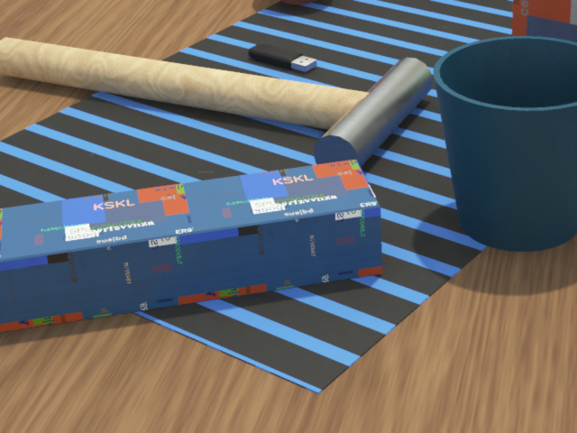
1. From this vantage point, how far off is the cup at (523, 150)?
Roughly 22 inches.
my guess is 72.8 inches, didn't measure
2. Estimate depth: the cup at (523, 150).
Roughly 22 inches.
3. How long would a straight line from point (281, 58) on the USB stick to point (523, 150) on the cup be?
Roughly 10.8 inches.
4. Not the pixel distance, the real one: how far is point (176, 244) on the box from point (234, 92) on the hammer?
Roughly 7.6 inches.
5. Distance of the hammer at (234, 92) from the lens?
Roughly 28.7 inches.
